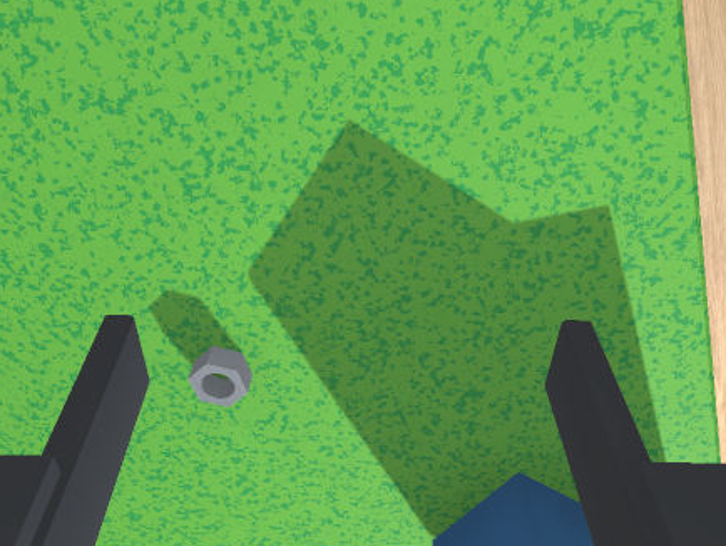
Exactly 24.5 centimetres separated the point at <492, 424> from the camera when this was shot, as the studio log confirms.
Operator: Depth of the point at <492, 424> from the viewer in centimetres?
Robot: 24.5 centimetres.
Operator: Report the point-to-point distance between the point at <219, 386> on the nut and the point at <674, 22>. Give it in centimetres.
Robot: ~17.7 centimetres.
